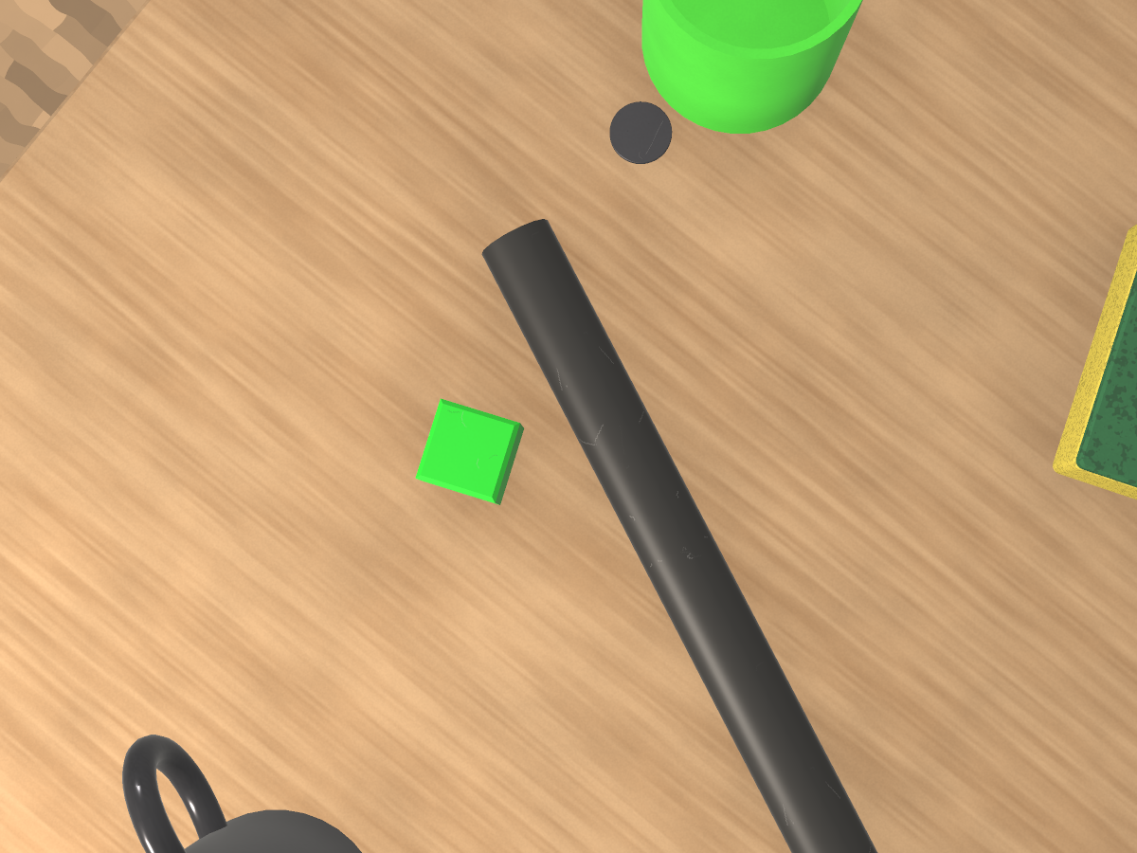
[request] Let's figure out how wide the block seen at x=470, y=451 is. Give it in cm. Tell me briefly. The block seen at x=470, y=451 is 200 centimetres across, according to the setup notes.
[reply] Roughly 2.8 centimetres. The 200 centimetres figure must have the wrong number or unit.
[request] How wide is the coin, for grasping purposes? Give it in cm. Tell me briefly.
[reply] 2.1 centimetres wide.
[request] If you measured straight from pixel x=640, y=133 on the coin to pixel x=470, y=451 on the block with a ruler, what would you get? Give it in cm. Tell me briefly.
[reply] approx 12.7 centimetres
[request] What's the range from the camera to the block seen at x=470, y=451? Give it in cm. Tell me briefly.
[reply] It's 57 centimetres away.
